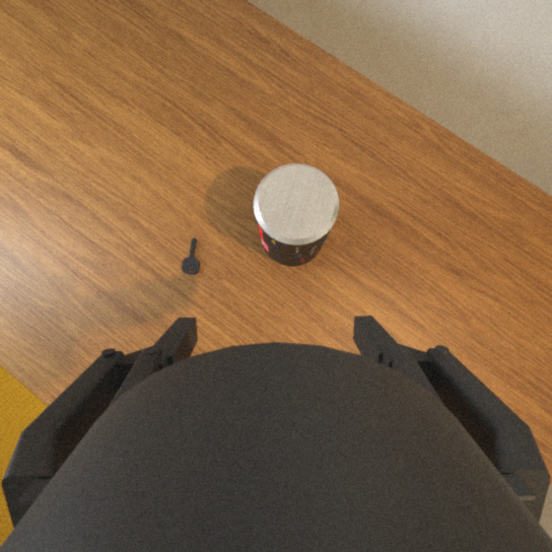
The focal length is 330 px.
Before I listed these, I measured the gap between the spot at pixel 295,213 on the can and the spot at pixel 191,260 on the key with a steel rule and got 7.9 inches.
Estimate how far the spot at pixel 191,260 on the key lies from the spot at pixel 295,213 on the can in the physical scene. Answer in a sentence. The distance from the spot at pixel 295,213 on the can to the spot at pixel 191,260 on the key is 7.9 inches.
